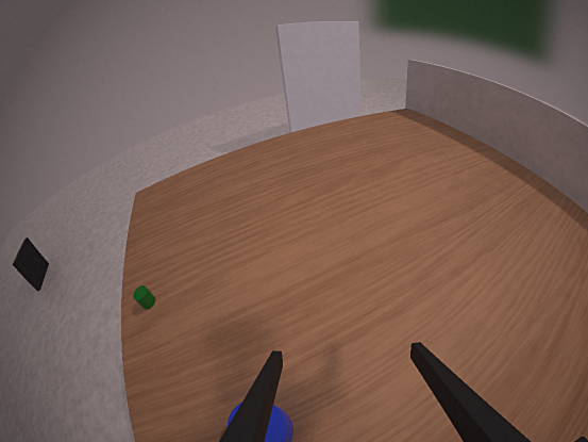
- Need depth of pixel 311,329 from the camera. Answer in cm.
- 24 cm
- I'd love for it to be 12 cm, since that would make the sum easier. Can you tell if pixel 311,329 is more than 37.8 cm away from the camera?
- no
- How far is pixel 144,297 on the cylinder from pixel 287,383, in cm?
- 20.5 cm
